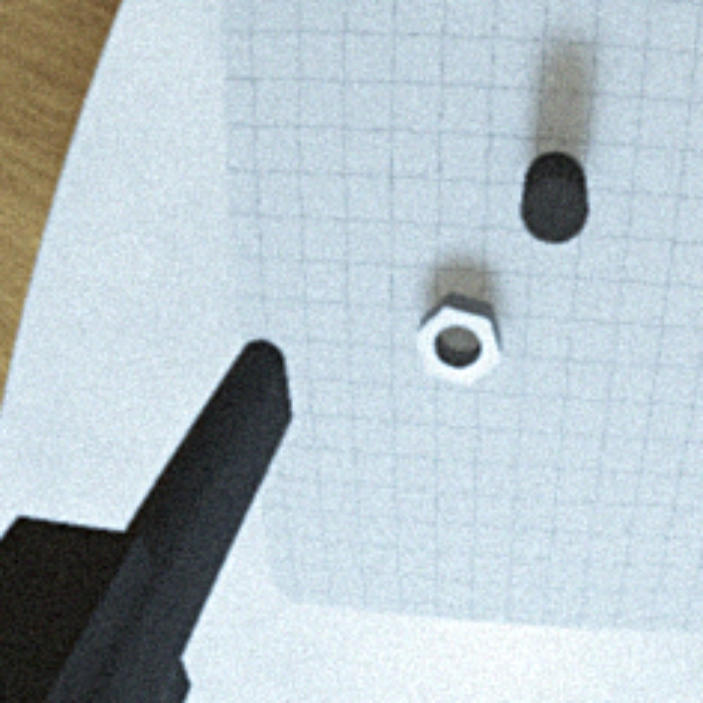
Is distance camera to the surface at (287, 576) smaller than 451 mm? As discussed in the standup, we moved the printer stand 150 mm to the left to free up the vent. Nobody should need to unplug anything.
Yes.
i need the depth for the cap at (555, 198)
230 mm.
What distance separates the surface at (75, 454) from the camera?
366 mm.
